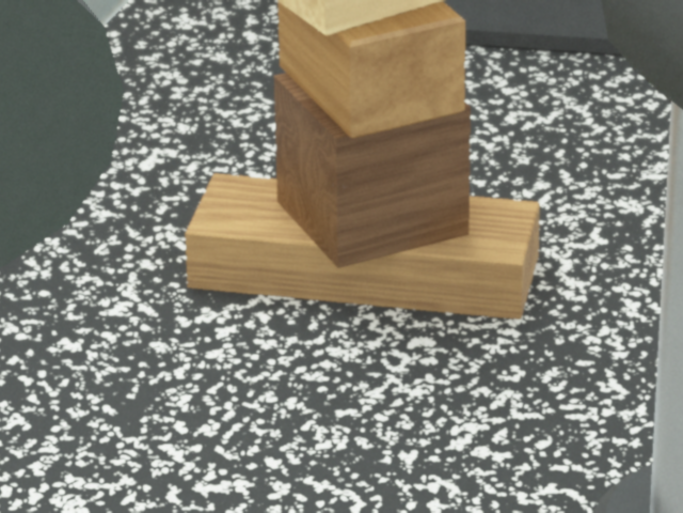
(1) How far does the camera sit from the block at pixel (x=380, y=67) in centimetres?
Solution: about 93.3 centimetres
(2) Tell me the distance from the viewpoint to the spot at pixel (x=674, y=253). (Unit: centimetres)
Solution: about 76.9 centimetres
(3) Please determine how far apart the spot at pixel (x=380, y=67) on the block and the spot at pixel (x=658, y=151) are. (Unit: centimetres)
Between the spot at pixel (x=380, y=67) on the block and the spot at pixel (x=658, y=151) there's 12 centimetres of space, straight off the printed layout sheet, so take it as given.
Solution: 12 centimetres
